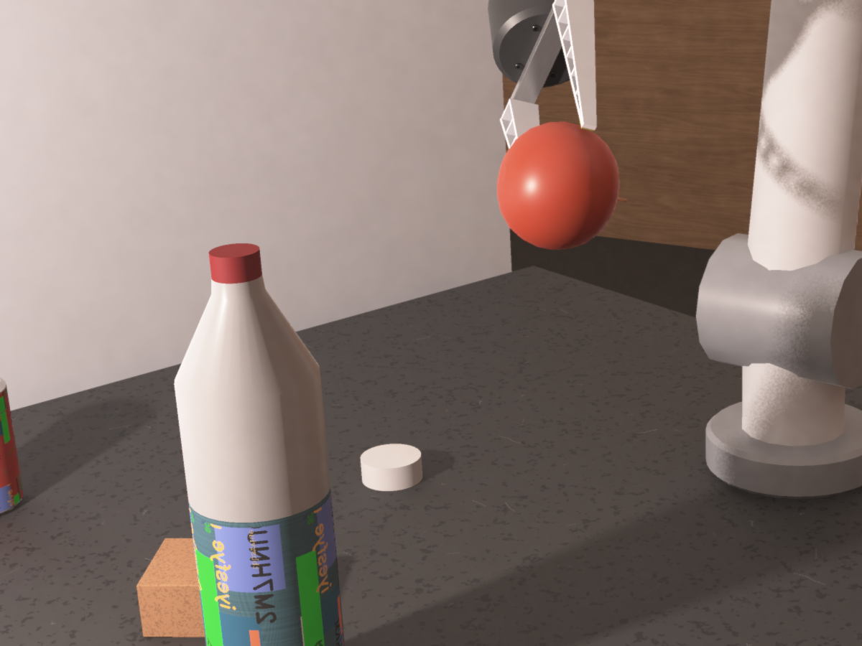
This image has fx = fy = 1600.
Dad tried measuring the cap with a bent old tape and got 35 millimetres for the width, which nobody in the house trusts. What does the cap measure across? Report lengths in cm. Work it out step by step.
Depth ≈ 135.7 cm
Edge pixels: (362, 469), (421, 465)
Size in pixels = √((421 - 362)² + (469 - 465)²) = 59 px
Actual size = depth × size in pixels / focal length = 135.7 × 59 / 1600 = 5.0 cm
